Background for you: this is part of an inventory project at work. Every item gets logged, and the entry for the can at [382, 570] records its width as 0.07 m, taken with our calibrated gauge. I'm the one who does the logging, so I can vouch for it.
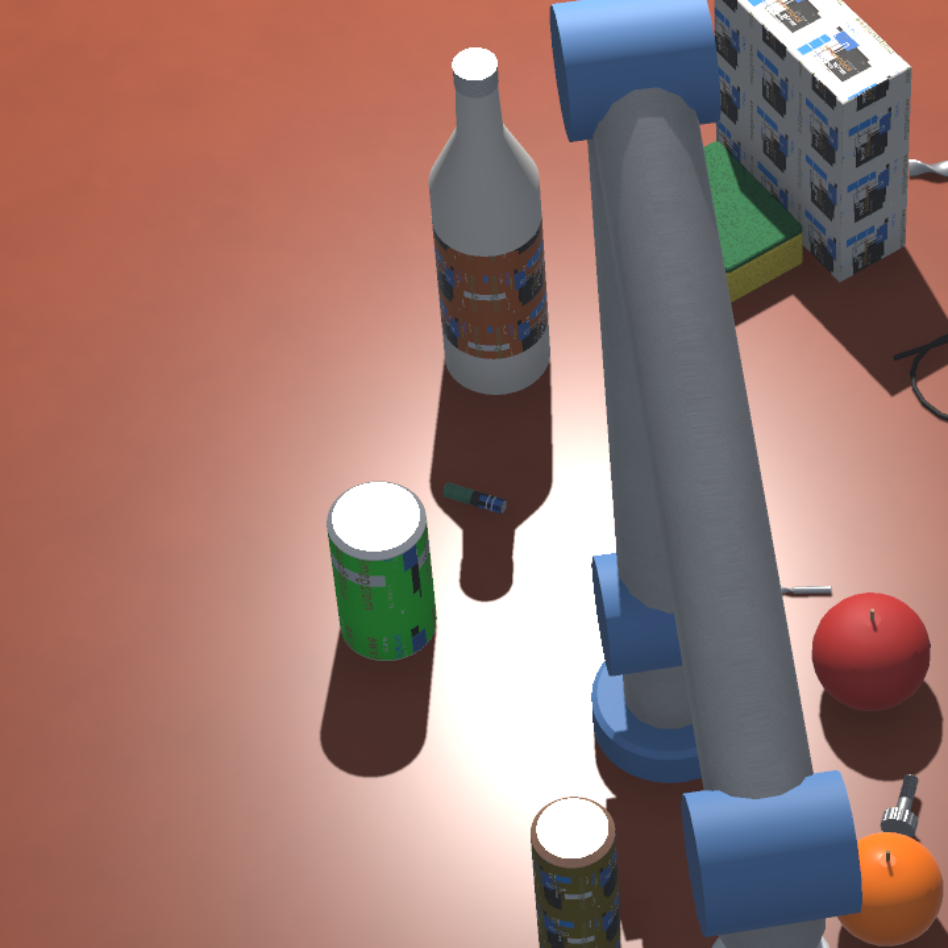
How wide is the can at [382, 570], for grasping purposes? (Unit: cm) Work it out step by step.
Real size ≈ 7.0 cm (given)
So the width is 7.0 cm.
